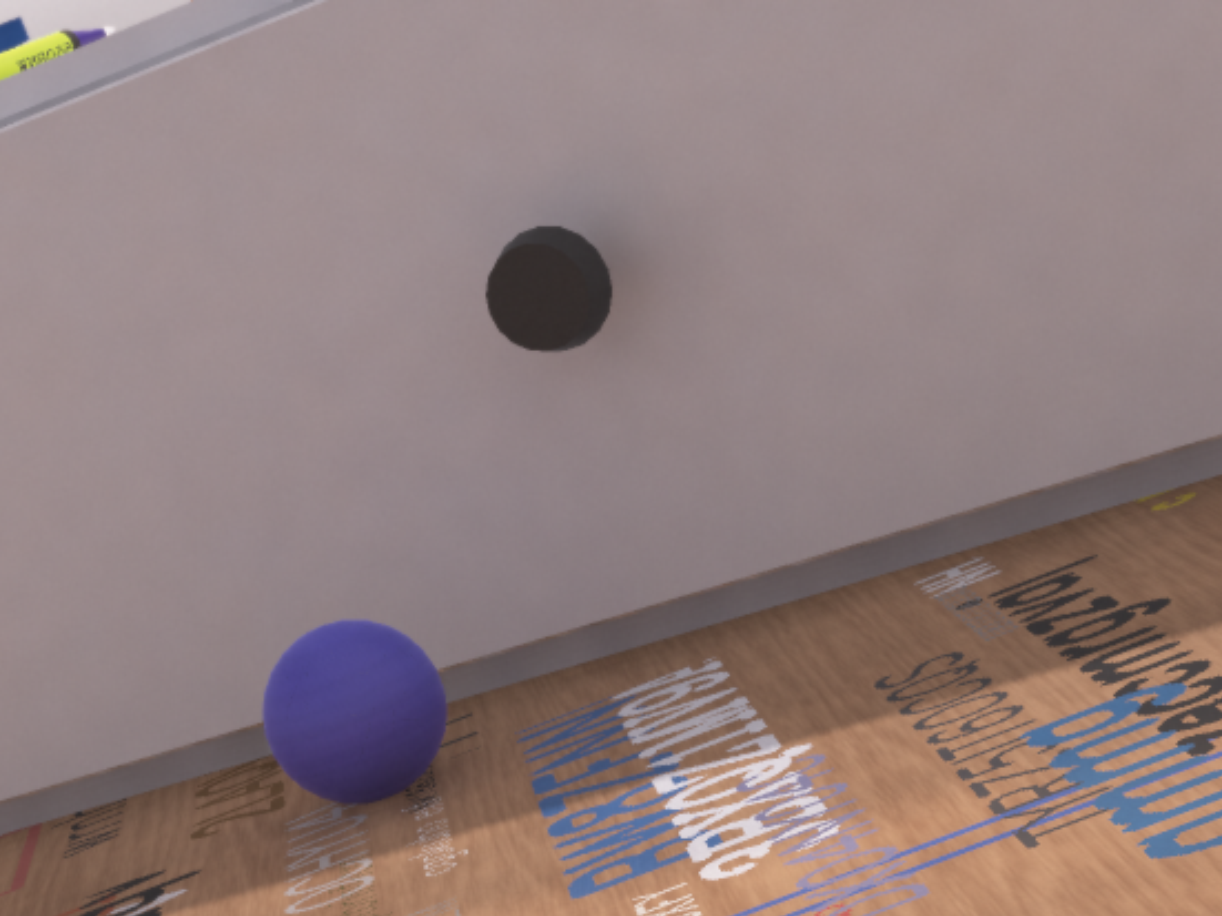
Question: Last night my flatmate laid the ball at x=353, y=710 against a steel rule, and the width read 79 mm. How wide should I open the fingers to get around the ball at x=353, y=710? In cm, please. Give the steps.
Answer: Real size = 7.9 cm (given)
No estimate is needed, so the answer is 7.9 cm.
